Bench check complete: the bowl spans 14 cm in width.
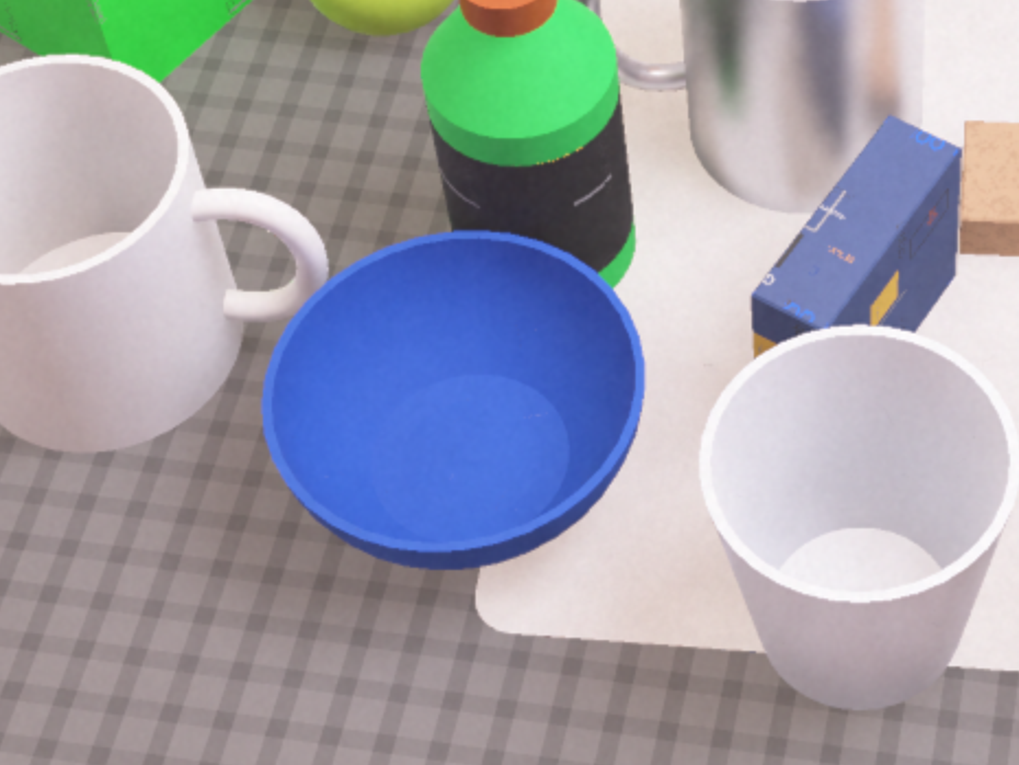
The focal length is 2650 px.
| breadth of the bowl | 14 cm |
